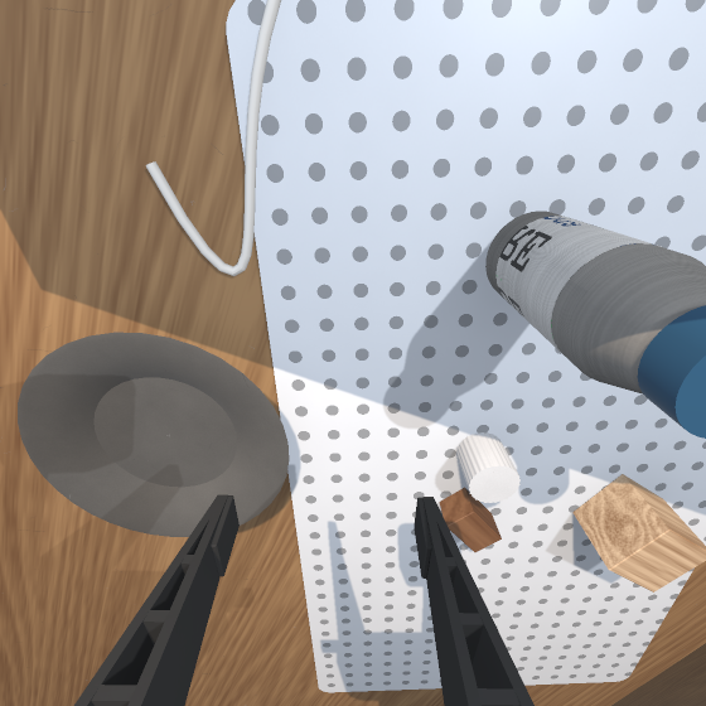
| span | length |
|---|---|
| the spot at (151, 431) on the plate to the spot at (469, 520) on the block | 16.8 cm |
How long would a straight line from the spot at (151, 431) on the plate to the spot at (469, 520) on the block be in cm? 16.8 cm
